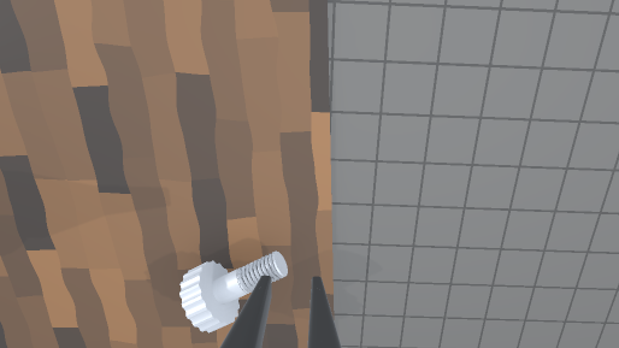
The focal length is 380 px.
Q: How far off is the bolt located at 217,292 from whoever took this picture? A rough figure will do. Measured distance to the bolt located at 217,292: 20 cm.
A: 20 cm
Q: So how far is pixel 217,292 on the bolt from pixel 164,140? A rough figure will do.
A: 8 cm
